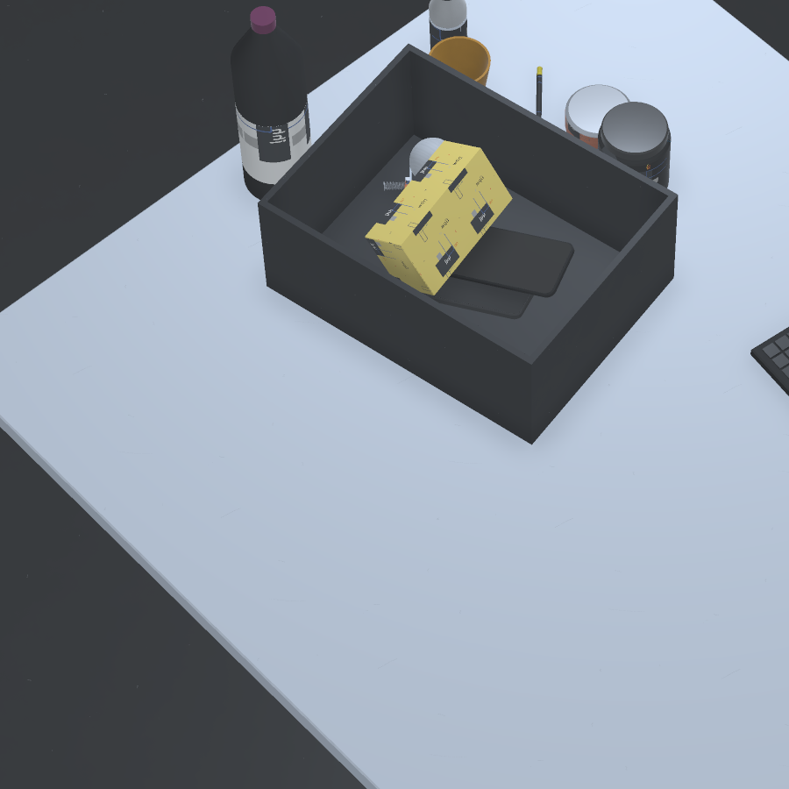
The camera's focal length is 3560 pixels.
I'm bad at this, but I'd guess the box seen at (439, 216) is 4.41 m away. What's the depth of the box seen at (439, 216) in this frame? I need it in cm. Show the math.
True size ≈ 10.7 cm
Edge pixels: (405, 186), (475, 244)
Apparent size = sqrt((475 - 405)^2 + (244 - 186)^2) = 91 px
Depth = focal length * true size / apparent size = 3560 * 10.7 / 91 = 418.6 cm
